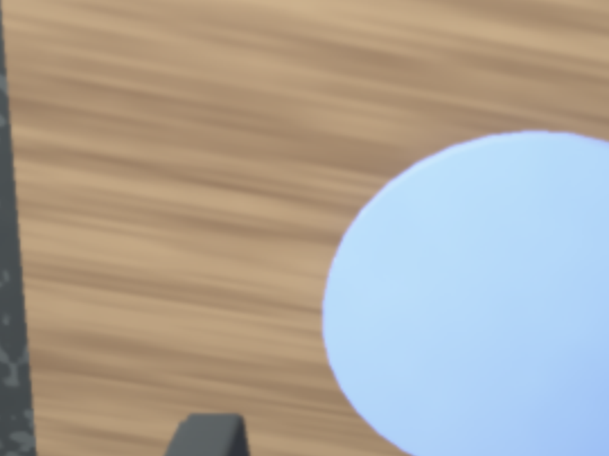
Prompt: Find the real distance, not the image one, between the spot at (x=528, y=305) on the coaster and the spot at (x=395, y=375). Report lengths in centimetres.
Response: 3.6 cm

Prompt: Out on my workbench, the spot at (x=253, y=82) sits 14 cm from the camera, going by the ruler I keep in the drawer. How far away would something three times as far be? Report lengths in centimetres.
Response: 42 cm

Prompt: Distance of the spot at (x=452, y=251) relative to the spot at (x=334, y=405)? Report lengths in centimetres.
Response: 5.4 cm

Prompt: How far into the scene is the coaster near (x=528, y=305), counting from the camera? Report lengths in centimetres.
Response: 14.8 cm

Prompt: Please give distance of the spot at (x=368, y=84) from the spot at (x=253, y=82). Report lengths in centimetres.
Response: 2.3 cm

